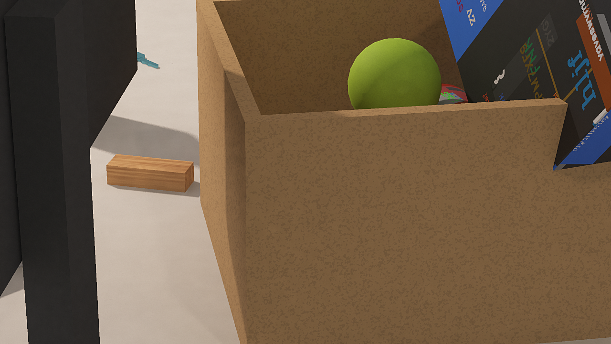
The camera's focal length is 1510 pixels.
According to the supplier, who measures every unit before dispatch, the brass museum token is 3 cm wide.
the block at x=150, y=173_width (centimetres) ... 3
